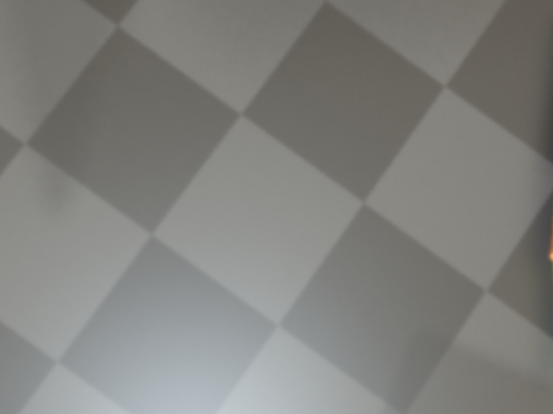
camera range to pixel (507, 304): 227 millimeters.
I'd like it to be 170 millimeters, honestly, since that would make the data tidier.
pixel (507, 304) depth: 227 millimeters.
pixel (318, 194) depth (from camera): 226 millimeters.
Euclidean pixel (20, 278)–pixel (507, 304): 112 millimeters.
